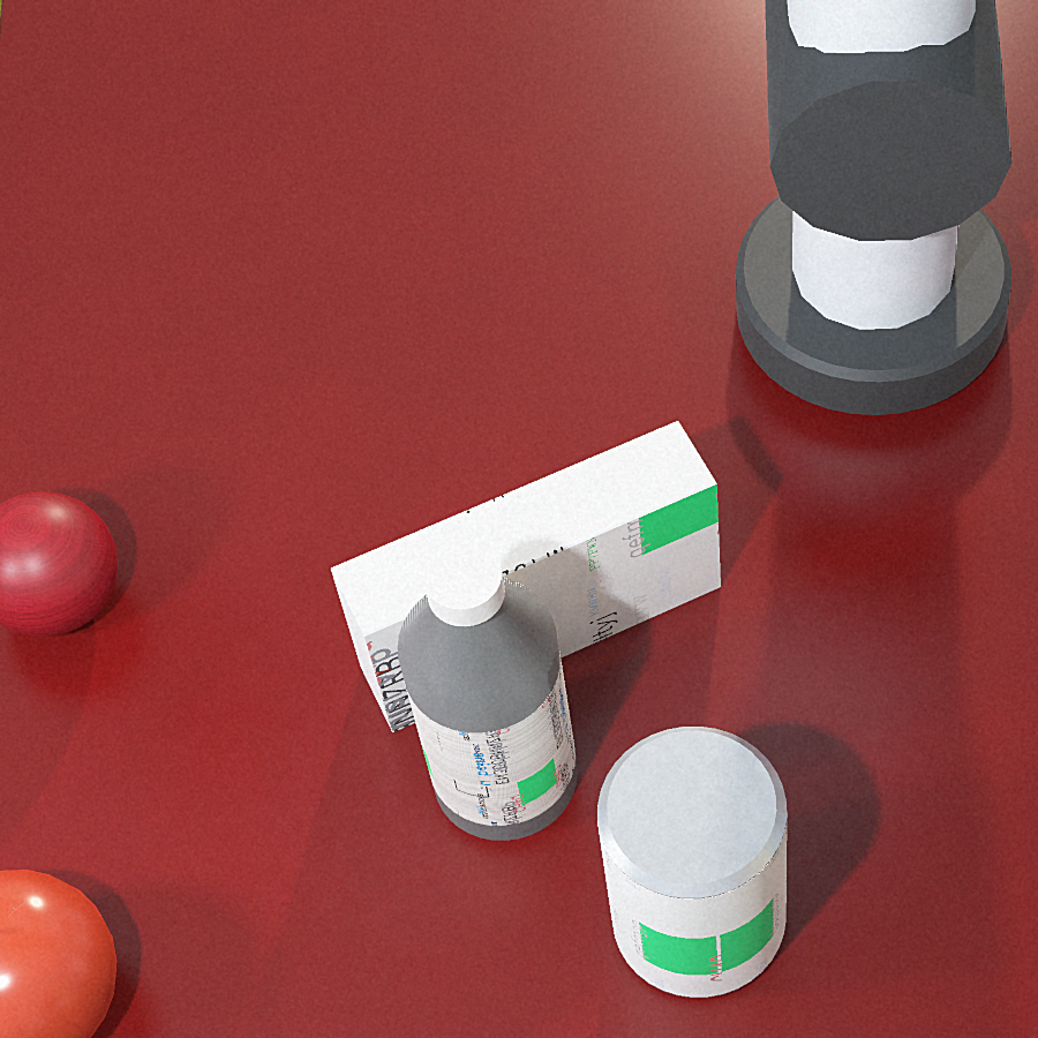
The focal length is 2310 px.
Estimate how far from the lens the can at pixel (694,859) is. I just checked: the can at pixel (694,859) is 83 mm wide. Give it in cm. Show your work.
True size ≈ 8.3 cm (your figure)
Edge pixels: (603, 862), (785, 862)
Size in the image = 785 - 603 = 182 px
Distance from the camera = focal length · true size / size in the image = 2310 · 8.3 / 182 = 105.3 cm
